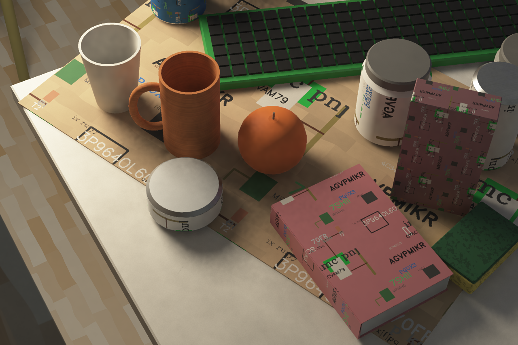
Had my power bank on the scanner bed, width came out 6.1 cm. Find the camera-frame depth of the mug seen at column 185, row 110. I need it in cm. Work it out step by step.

True span ≈ 10.3 cm
Edge pixels: (128, 105), (219, 104)
Apparent span = sqrt((219 - 128)^2 + (105 - 104)^2) = 91 px
Focal length ≈ 980 px
Distance = focal length * true span / apparent span = 980 * 10.3 / 91 = 110.9 cm
